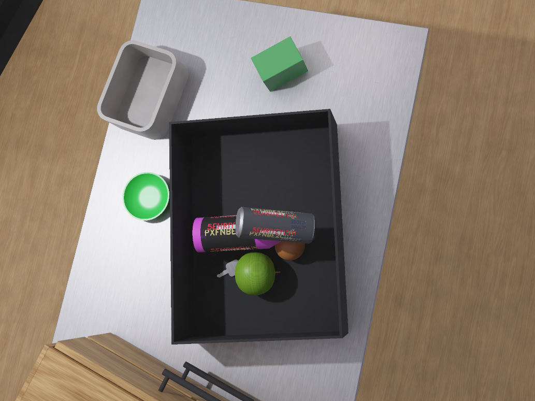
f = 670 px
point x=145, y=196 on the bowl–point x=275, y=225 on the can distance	13.4 inches.
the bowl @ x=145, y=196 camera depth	53.1 inches.
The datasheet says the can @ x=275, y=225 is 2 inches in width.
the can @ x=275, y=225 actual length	5.4 inches.
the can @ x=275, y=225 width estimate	2 inches.
